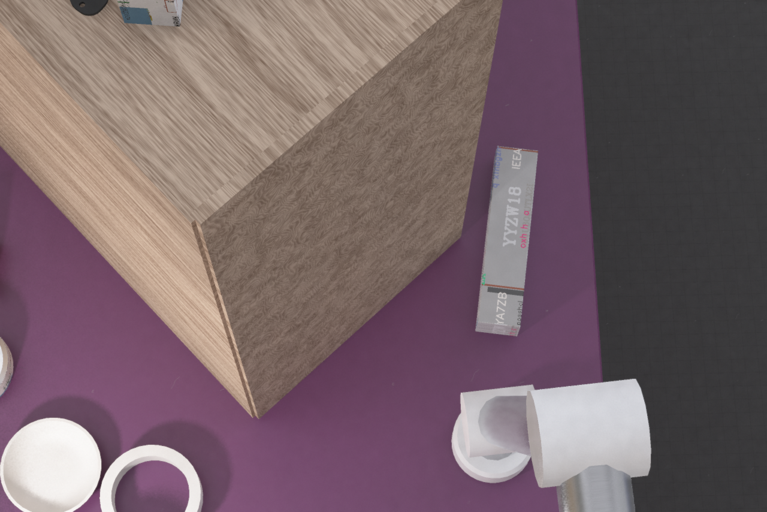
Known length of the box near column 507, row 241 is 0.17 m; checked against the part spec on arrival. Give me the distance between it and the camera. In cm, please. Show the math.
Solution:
Real size ≈ 17.0 cm (given)
Edge pixels: (497, 333), (517, 148)
Size in the image = sqrt((517 - 497)^2 + (333 - 148)^2) = 186 px
Focal length ≈ 1650 px
Distance from the camera = focal length * real size / size in the image = 1650 * 17.0 / 186 = 150.8 cm
